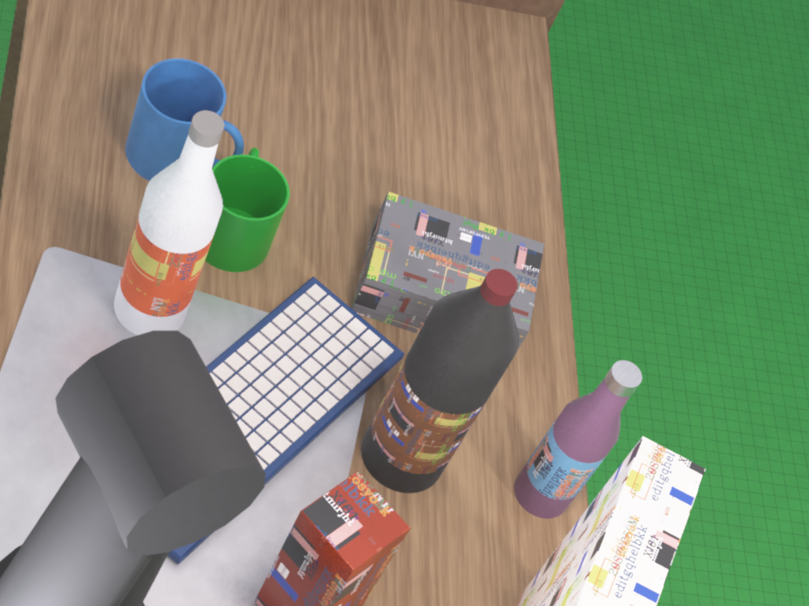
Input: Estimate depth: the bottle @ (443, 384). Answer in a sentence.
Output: Relative to the camera, the bottle @ (443, 384) sits at a depth of 1.72 m.
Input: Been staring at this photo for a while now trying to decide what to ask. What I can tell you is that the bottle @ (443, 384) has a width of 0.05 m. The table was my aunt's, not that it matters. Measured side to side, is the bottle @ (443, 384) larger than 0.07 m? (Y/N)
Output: N.
